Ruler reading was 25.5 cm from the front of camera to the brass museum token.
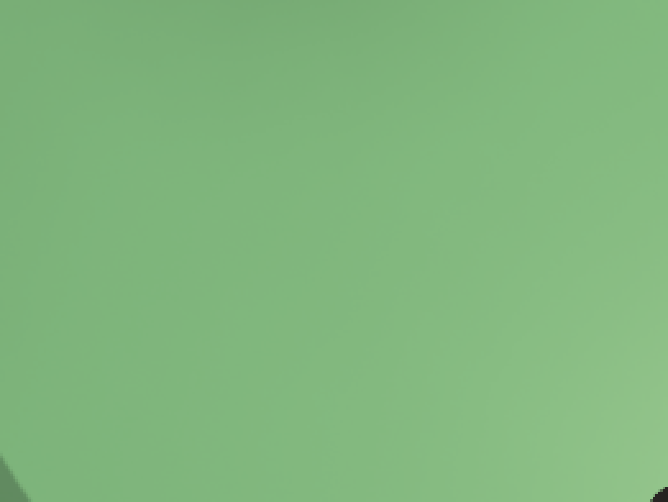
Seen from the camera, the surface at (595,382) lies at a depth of 21.3 cm.
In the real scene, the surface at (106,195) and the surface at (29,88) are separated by 2.1 cm, point to point.
